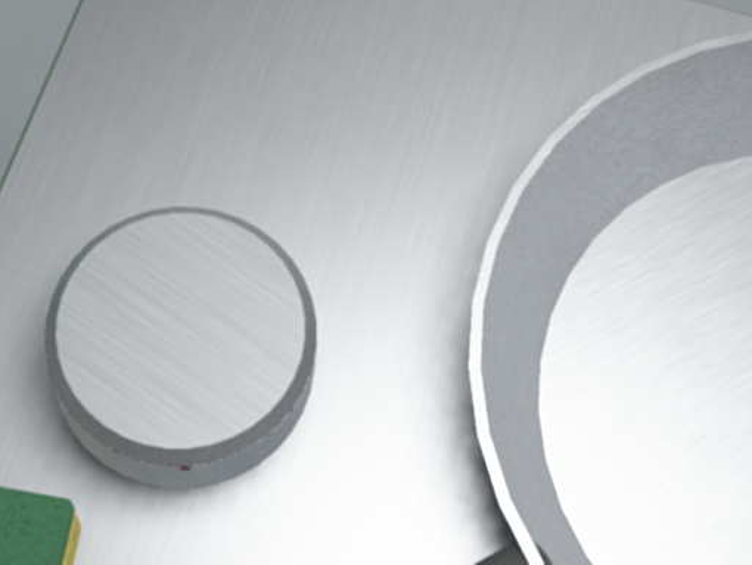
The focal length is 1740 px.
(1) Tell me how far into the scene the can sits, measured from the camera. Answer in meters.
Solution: approx. 0.536 metres
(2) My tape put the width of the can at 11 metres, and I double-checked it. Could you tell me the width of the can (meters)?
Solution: It looks closer to 0.084 metres, so I'd double-check that 11 metres.
